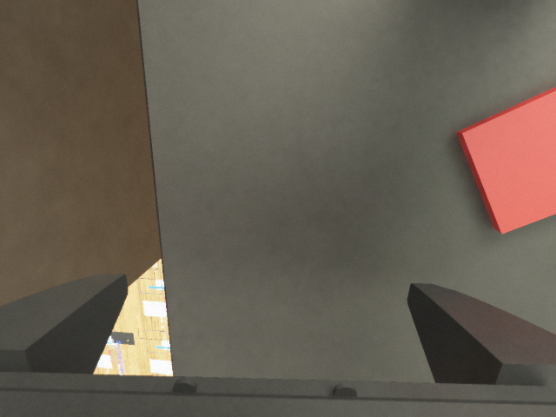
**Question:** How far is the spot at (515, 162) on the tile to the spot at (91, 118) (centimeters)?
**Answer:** 67.8

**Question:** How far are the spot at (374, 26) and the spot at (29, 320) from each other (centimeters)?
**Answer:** 15.2

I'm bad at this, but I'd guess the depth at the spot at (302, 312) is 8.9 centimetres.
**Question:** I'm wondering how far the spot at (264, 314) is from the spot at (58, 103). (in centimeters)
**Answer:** 55.8

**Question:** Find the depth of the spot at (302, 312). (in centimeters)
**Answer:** 17.7

